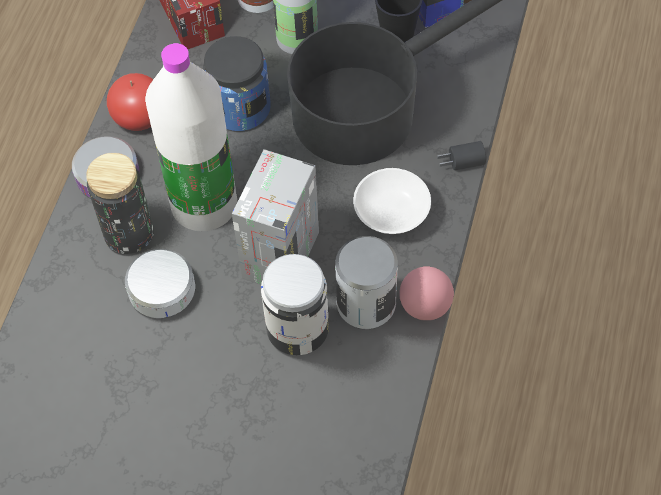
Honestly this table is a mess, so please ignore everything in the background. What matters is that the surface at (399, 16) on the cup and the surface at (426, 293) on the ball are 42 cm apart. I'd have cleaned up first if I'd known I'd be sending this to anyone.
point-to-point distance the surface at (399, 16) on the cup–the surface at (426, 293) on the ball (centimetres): 42
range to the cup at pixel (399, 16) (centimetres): 178
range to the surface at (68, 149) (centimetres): 287
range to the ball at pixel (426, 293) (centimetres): 158
